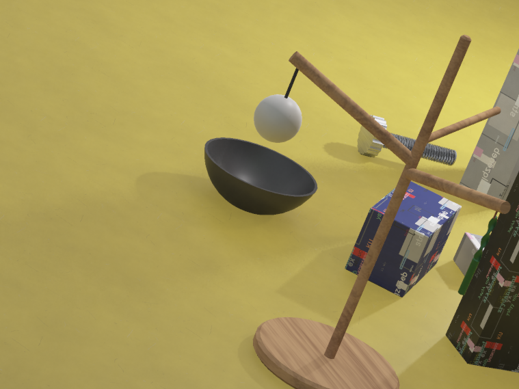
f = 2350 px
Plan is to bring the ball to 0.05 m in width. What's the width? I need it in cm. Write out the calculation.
Distance ≈ 206.5 cm
Edge pixels: (254, 118), (301, 118)
Span in pixels = 301 - 254 = 47 px
Real span = distance · span in pixels / focal length = 206.5 · 47 / 2350 = 4.1 cm
